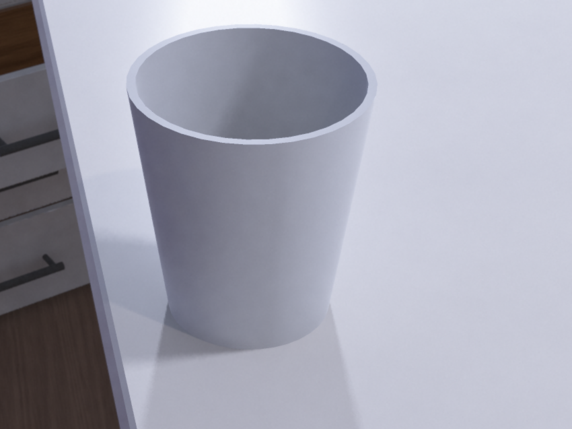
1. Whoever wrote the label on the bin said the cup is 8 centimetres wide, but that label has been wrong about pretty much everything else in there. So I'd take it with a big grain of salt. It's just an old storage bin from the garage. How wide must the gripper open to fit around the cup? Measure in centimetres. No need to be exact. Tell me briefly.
Around 7 centimetres, I'd say.
